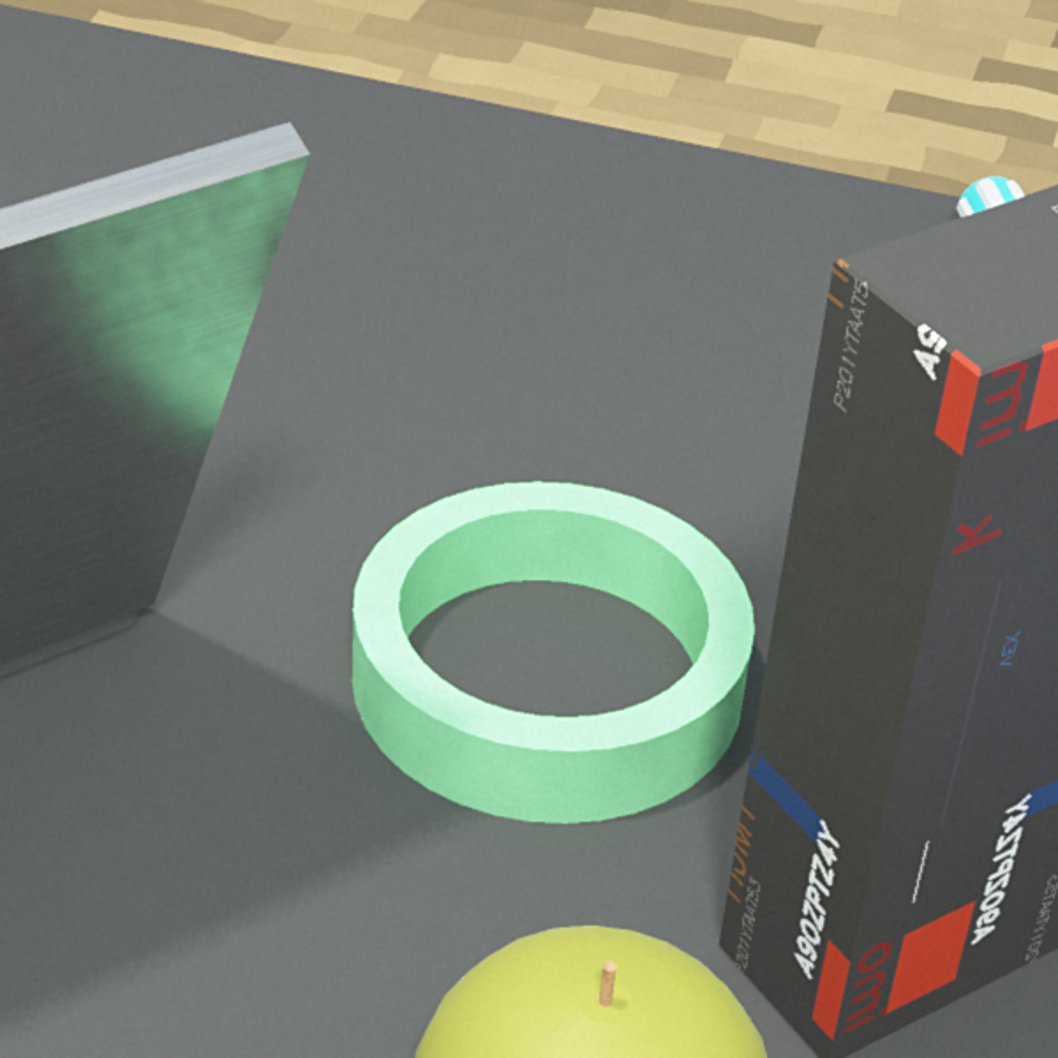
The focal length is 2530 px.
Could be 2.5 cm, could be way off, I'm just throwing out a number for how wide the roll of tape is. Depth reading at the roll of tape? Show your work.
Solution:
Actual size: about 9.5 cm
Edge pixels: (354, 621), (744, 684)
Size in the image = sqrt((744 - 354)^2 + (684 - 621)^2) = 395 px
Depth = focal length * actual size / size in the image = 2530 * 9.5 / 395 = 60.8 cm
